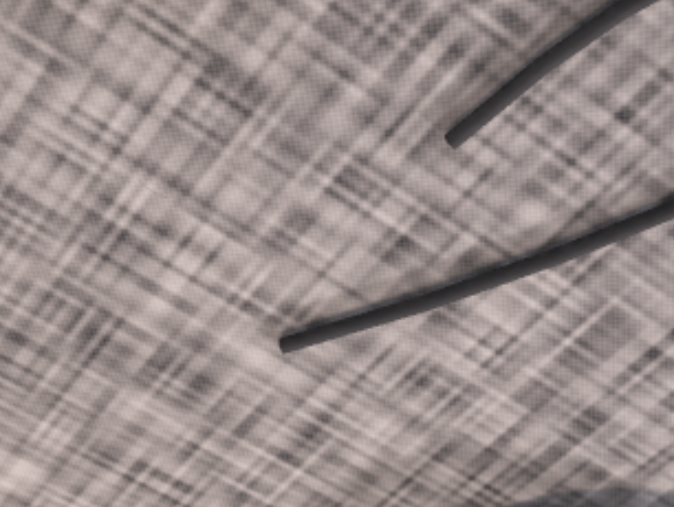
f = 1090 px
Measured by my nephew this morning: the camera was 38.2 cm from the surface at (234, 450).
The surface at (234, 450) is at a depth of 38.2 cm.
